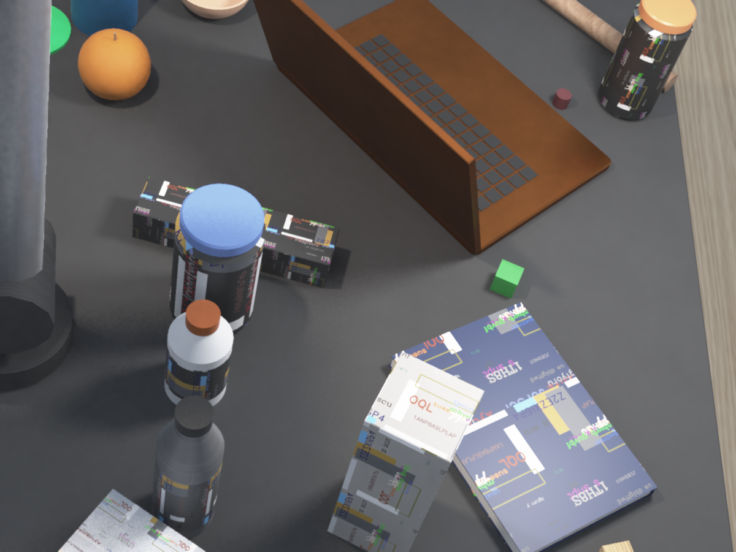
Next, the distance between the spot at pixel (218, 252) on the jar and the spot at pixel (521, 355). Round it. about 13 inches
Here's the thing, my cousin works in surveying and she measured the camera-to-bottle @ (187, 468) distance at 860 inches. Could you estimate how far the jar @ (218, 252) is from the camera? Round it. about 43 inches
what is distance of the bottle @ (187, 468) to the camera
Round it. It looks closer to 39 inches, so I'd double-check that 860 inches.
